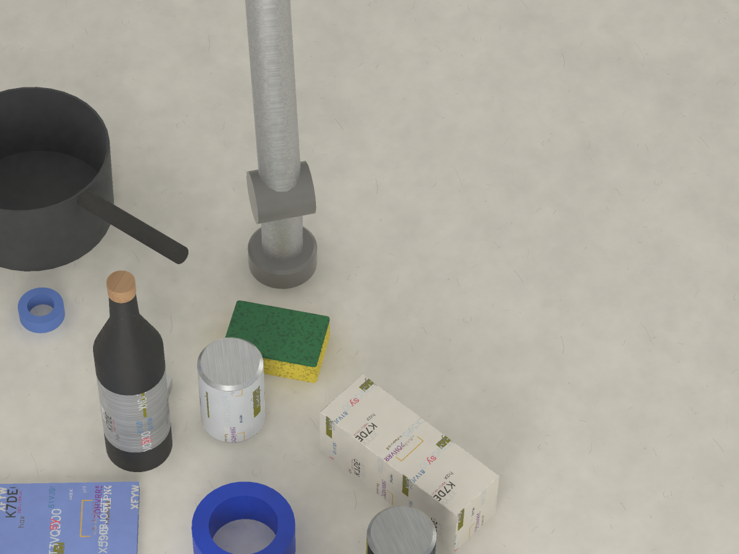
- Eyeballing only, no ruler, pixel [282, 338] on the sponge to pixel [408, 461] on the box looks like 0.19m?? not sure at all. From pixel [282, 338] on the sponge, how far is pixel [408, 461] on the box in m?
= 0.25
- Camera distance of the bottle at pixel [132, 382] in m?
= 2.49
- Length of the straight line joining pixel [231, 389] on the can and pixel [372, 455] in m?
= 0.17
